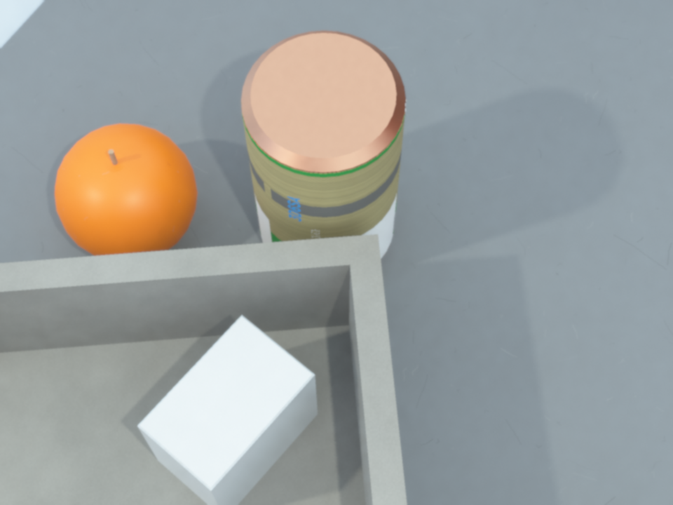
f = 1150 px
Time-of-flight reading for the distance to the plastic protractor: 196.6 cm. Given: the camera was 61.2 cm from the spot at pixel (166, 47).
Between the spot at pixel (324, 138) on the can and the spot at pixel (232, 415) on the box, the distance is 11.8 cm.
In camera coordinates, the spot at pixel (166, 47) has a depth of 61.2 cm.
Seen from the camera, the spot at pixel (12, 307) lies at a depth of 49.1 cm.
